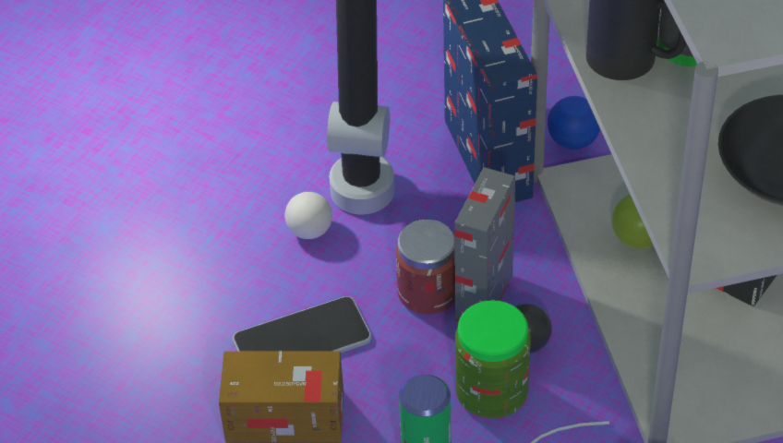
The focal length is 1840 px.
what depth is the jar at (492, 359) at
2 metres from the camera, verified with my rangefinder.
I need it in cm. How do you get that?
Distance from the camera ≈ 200.0 cm (from the question)
So the depth is 200.0 cm.
